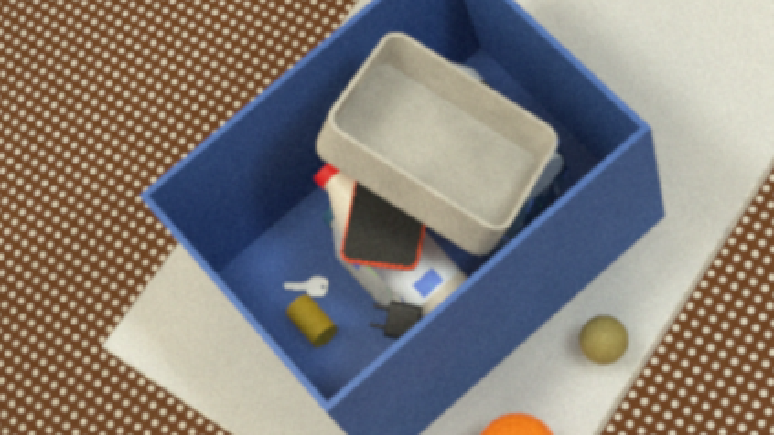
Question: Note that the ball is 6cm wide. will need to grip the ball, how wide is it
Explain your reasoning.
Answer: Actual size = 6.0 cm (your figure)
Answer: 6.0 cm
